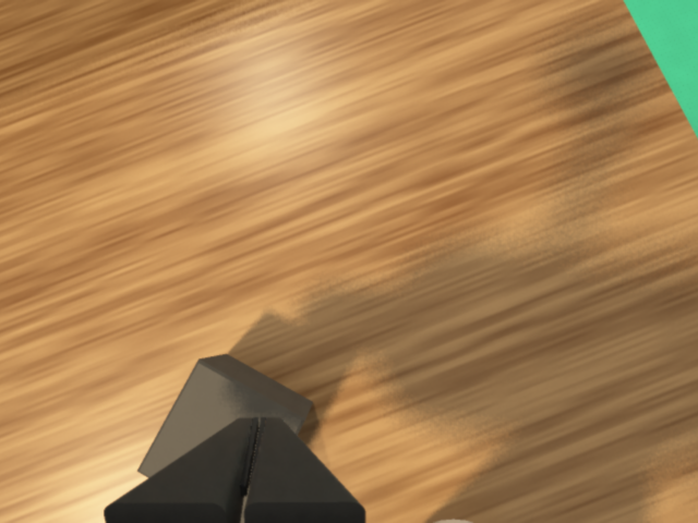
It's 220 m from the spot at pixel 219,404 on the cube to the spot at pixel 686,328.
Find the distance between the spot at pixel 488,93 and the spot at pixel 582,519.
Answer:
That's roughly 207 mm.
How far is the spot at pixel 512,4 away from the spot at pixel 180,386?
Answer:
Approximately 258 mm.
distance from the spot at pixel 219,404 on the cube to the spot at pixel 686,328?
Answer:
That 220 m doesn't fit this picture. I'd estimate 215 mm.
